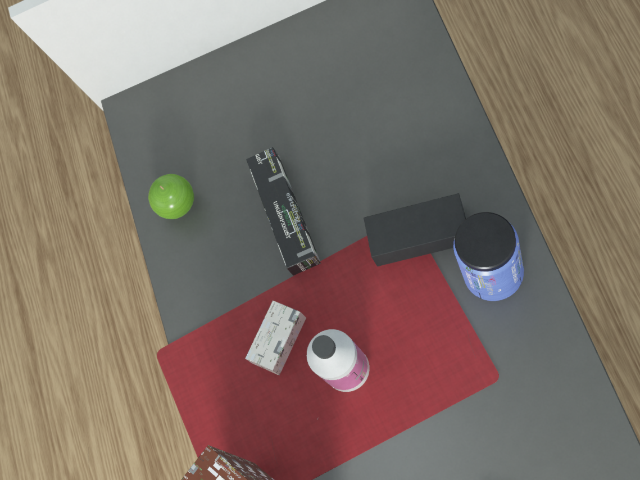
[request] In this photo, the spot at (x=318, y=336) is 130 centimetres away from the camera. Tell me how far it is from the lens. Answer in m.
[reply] 1.3
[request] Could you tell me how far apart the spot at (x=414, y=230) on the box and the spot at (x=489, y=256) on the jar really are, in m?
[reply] 0.17
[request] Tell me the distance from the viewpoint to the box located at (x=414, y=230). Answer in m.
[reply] 1.42
